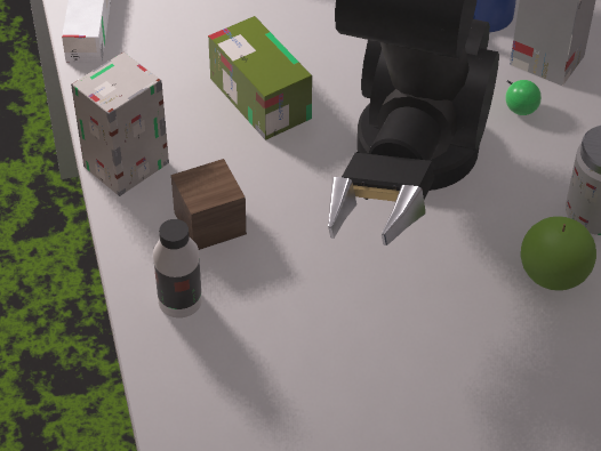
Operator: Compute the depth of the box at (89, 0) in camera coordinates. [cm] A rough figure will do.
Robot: Somewhere near 183 centimetres.
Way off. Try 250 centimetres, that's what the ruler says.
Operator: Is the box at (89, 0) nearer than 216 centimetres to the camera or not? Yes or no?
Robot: No
